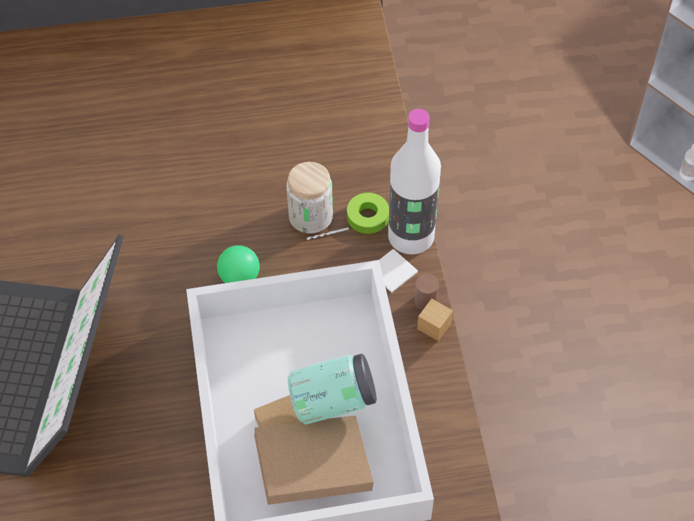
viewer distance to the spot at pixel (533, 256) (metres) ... 3.07
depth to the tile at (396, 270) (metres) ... 1.99
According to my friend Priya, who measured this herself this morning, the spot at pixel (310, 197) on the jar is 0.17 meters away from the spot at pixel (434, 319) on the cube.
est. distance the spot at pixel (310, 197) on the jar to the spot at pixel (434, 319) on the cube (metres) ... 0.17
